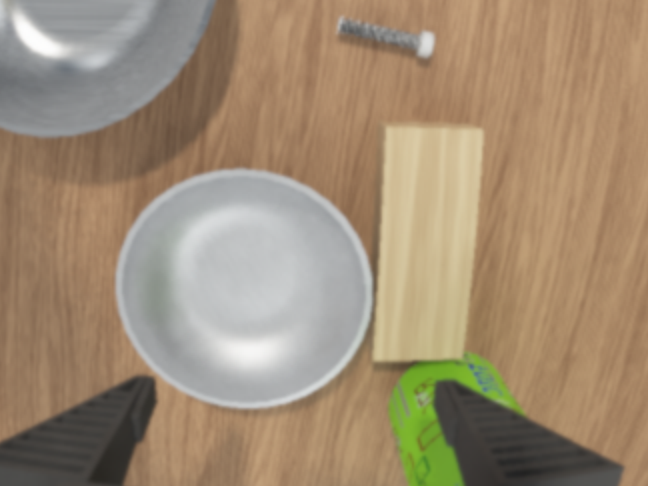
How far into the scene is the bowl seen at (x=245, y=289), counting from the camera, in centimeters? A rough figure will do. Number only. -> 31
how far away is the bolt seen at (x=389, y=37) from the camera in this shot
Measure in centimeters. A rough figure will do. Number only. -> 28
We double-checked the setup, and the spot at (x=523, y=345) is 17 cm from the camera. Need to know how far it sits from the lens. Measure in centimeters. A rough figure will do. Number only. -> 17
